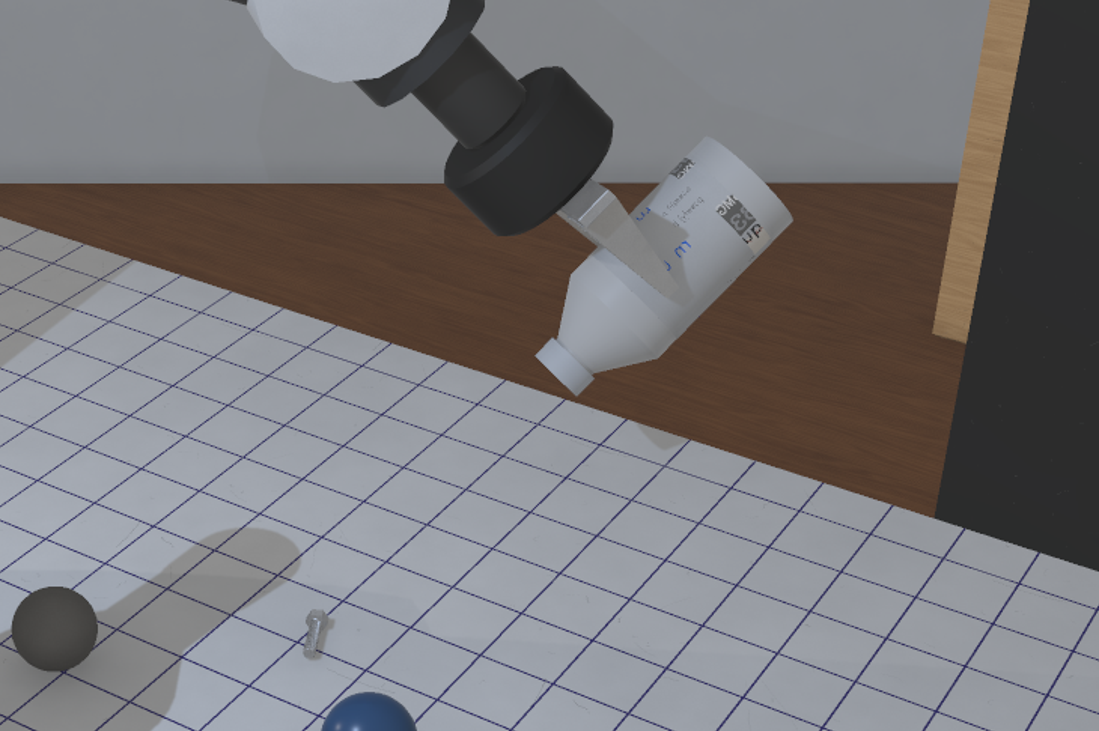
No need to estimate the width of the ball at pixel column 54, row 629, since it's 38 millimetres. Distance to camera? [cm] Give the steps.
Actual size ≈ 3.8 cm (given)
Opposite edges: (12, 629), (97, 629)
Size in pixels = 97 - 12 = 85 px
Focal length ≈ 2050 px
Distance = focal length × actual size / size in pixels = 2050 × 3.8 / 85 = 91.6 cm
